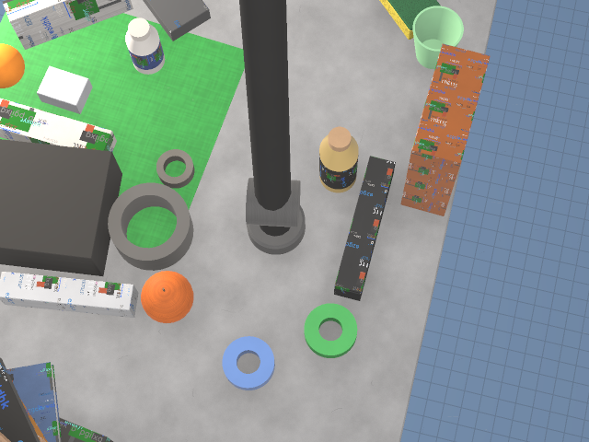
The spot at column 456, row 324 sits 2.41 m from the camera.
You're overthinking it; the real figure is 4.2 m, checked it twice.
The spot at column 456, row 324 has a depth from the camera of 4.2 m.
